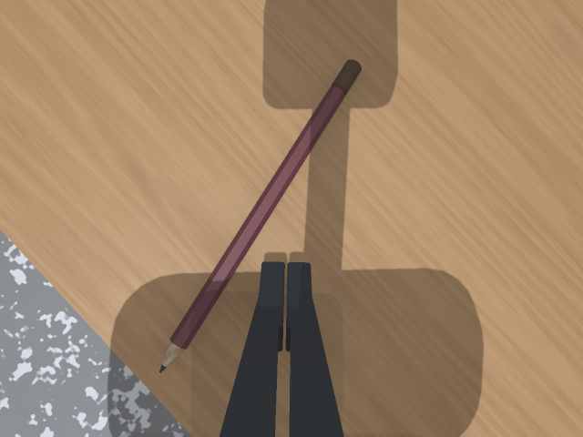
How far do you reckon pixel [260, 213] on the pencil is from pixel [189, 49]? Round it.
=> 0.07 m
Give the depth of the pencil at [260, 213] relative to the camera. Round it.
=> 0.17 m
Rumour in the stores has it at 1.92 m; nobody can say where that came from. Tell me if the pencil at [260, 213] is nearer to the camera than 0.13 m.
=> no
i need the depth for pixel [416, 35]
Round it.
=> 0.19 m
